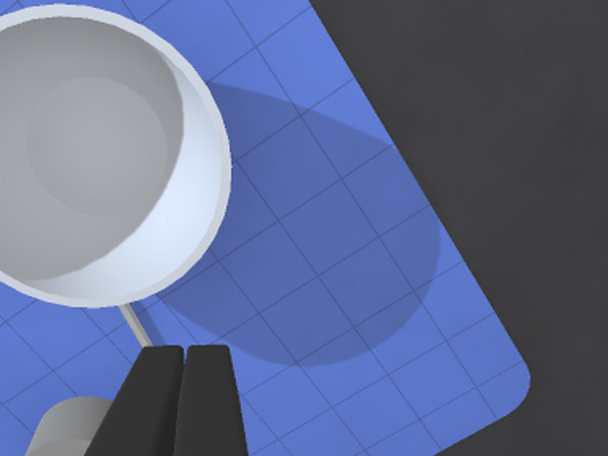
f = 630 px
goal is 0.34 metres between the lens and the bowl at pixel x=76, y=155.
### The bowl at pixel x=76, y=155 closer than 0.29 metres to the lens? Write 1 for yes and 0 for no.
1

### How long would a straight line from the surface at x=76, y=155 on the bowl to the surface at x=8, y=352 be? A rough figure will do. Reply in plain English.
approx 0.08 metres

